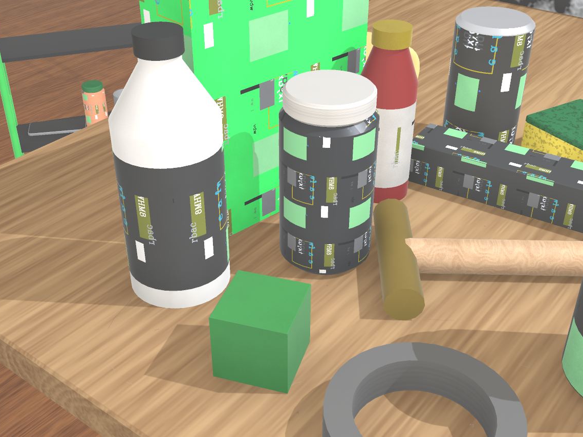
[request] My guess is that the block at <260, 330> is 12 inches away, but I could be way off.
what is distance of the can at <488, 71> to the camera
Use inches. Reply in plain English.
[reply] Somewhere near 24.9 inches.
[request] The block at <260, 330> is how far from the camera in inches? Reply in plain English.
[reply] Approximately 16.6 inches.
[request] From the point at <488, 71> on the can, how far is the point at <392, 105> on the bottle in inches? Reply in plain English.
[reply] Roughly 4.4 inches in a straight line.
